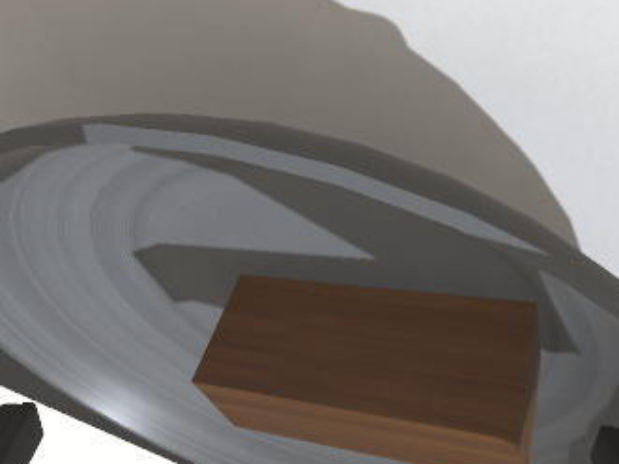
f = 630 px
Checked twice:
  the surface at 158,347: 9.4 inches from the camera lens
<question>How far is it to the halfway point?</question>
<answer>That would be 4.7 inches.</answer>
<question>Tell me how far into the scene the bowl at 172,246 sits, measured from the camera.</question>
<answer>Depth: 7.8 inches.</answer>
